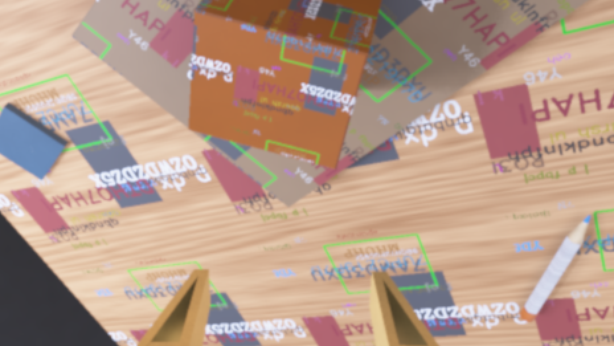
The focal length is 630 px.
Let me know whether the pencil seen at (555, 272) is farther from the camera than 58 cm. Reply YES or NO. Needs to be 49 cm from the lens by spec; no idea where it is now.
NO.
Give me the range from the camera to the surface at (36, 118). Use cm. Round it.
Approximately 43 cm.
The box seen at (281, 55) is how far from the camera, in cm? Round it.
Close to 25 cm.
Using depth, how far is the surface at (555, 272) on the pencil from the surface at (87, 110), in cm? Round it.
32 cm or so.
